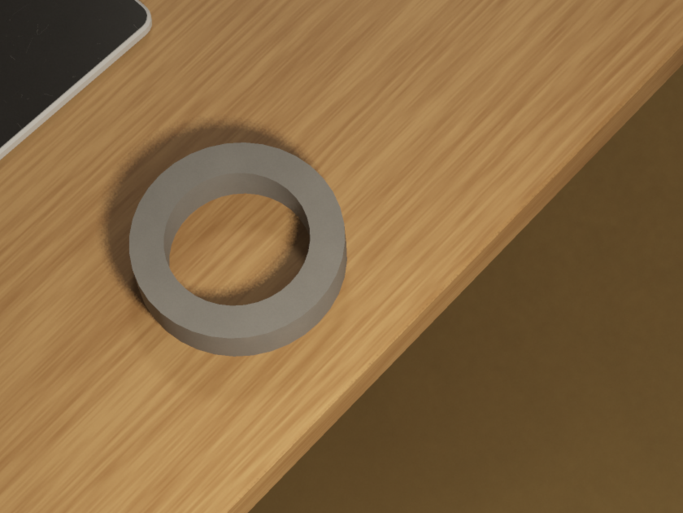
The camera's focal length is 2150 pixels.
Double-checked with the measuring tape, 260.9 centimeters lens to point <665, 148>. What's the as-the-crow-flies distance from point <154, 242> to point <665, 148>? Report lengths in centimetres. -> 136
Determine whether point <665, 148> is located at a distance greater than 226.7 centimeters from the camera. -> Yes.
